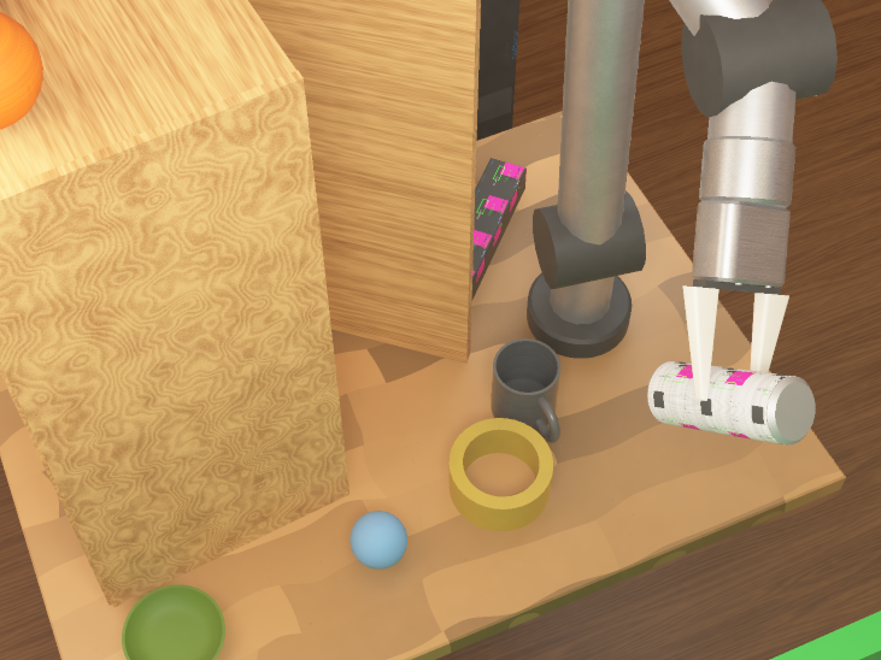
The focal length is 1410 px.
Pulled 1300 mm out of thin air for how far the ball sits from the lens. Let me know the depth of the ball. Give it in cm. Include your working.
True size ≈ 5.5 cm
Opposite edges: (350, 540), (406, 540)
Size in the image = 406 − 350 = 56 px
Distance = focal length × true size / size in the image = 1410 × 5.5 / 56 = 138.5 cm
